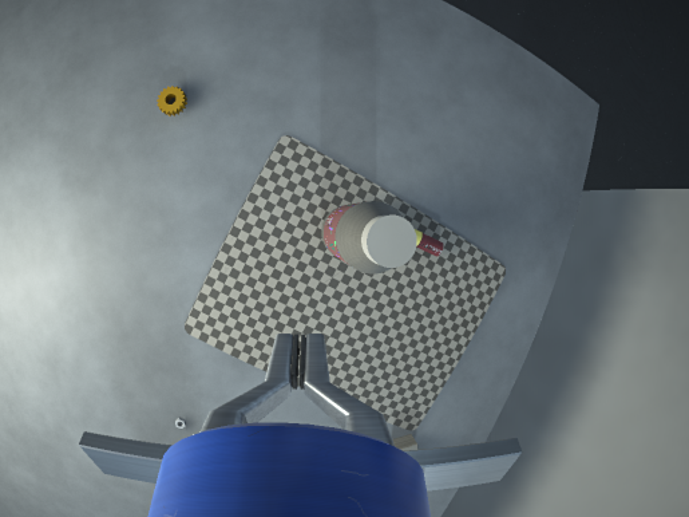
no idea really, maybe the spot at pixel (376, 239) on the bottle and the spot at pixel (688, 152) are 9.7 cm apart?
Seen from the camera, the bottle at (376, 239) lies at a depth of 21.2 cm.
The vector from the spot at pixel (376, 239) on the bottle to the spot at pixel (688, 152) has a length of 242.9 cm.
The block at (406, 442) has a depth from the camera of 36.4 cm.
